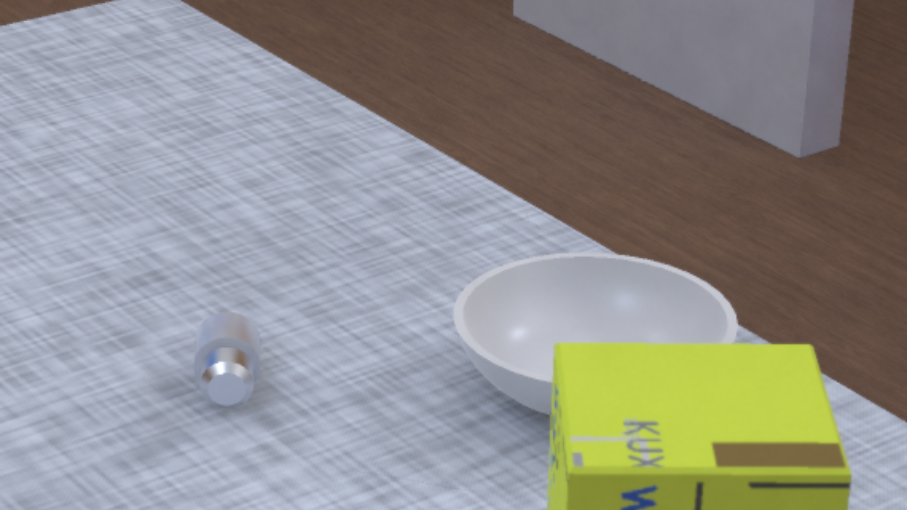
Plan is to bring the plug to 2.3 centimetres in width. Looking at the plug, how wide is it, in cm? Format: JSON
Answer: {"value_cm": 2}
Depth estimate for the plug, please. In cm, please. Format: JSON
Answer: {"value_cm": 72.9}
